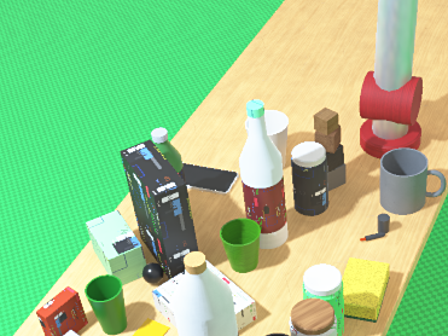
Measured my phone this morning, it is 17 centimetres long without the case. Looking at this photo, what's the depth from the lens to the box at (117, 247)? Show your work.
Actual size ≈ 14.2 cm
Opposite edges: (99, 216), (136, 279)
Size in pixels = √((136 − 99)² + (279 − 216)²) = 73 px
Focal length ≈ 850 px
Distance = focal length × actual size ÷ size in pixels = 850 × 14.2 ÷ 73 = 165.3 cm
